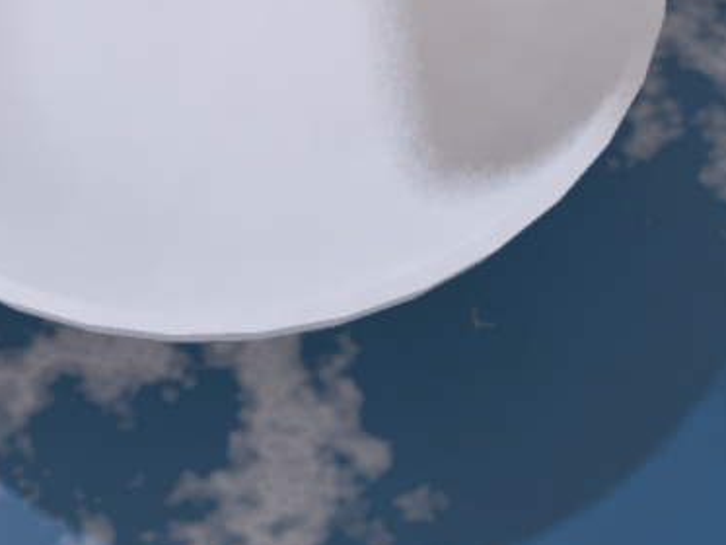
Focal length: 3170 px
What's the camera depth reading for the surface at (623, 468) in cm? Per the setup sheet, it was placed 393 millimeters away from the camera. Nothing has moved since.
39.3 cm
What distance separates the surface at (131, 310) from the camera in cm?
37 cm
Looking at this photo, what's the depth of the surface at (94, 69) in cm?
41.7 cm
